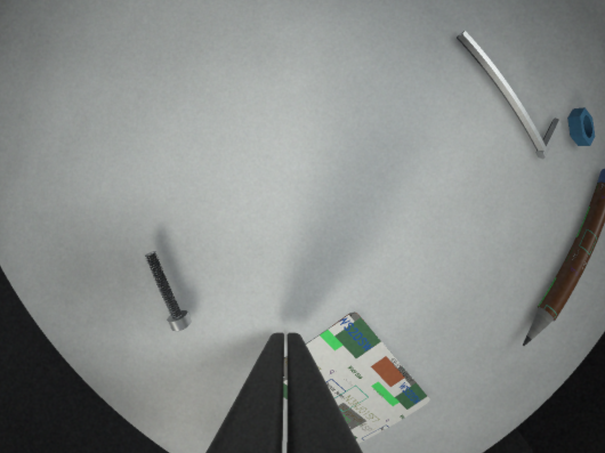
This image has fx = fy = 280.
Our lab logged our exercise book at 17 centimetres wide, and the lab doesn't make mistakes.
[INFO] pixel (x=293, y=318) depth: 10.8 centimetres
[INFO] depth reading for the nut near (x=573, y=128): 9.6 centimetres
